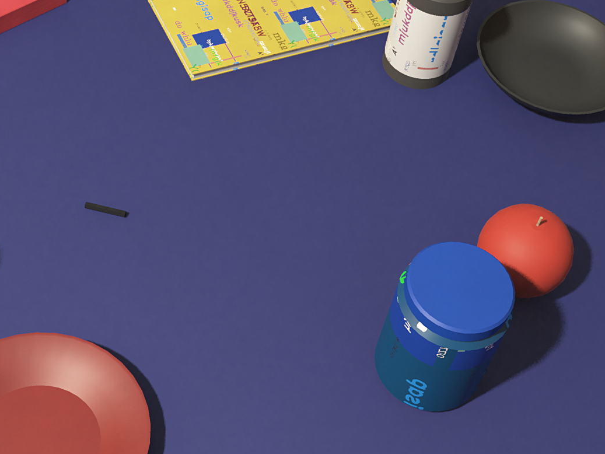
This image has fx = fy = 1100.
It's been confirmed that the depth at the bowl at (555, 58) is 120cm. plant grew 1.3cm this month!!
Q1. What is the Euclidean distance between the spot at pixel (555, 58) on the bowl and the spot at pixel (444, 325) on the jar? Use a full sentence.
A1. The straight-line distance between the spot at pixel (555, 58) on the bowl and the spot at pixel (444, 325) on the jar is 48.3cm.

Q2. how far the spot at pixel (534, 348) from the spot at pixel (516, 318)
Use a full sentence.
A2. The Euclidean distance from the spot at pixel (534, 348) to the spot at pixel (516, 318) measures 3.3cm.

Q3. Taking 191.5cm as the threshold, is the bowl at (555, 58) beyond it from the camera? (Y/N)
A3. N

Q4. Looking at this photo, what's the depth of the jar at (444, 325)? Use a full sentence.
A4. The jar at (444, 325) has a depth from the camera of 82.8cm.

